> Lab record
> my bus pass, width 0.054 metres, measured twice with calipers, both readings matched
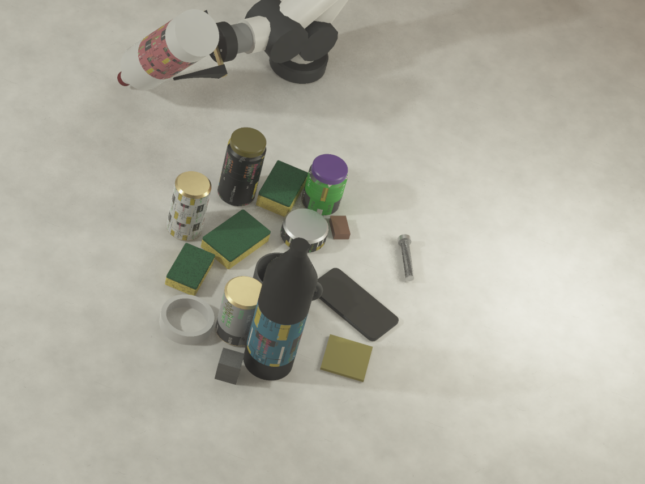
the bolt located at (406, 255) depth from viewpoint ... 3.9 metres
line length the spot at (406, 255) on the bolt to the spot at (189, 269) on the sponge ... 0.4 metres
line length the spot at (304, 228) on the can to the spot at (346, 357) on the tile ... 0.3 metres
